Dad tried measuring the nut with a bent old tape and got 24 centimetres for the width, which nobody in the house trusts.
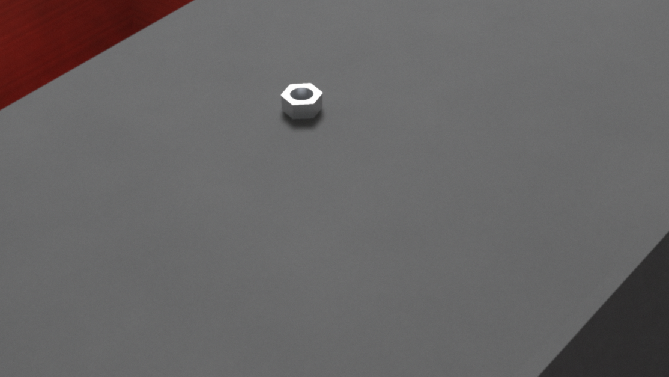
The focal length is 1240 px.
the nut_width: 1 centimetre
